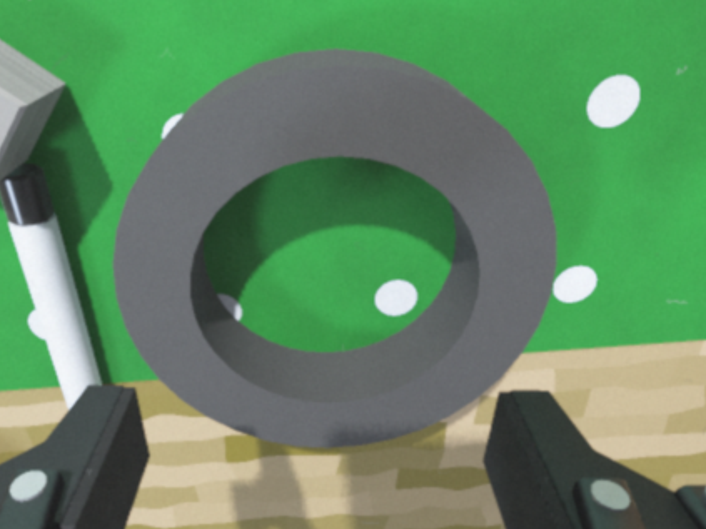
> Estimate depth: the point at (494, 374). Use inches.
Its depth is about 6.3 inches.
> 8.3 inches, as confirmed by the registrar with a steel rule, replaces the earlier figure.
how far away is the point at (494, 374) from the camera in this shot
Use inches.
8.3 inches, going by the figure you gave.
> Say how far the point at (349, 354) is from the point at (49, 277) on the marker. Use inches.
4.9 inches
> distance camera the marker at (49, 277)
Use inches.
7.5 inches.
